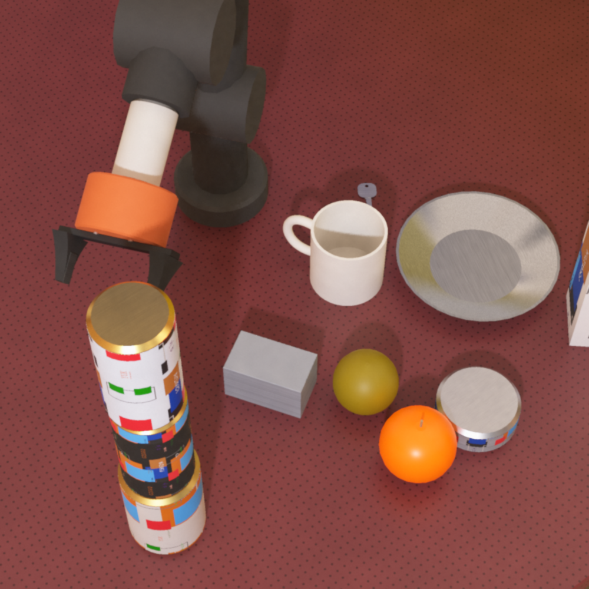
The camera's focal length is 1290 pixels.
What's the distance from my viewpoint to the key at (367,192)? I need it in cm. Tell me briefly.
Close to 148.8 cm.
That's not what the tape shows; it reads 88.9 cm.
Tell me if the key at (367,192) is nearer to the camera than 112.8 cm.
Yes
